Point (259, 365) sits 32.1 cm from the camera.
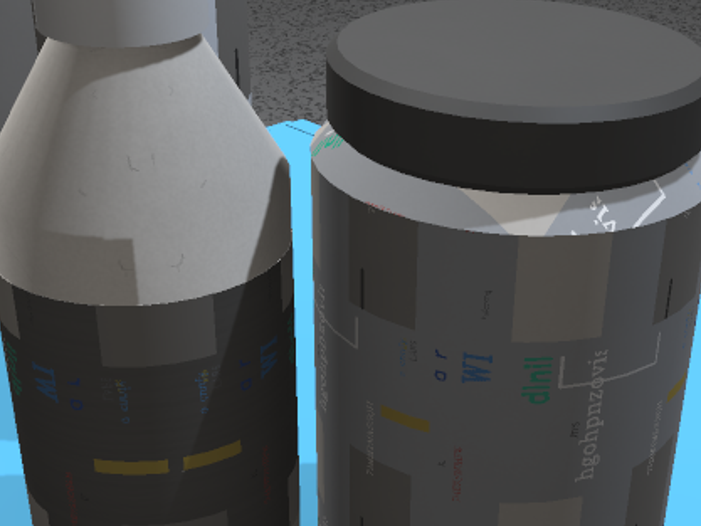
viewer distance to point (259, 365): 32.1 cm
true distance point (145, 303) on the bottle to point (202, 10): 7.2 cm
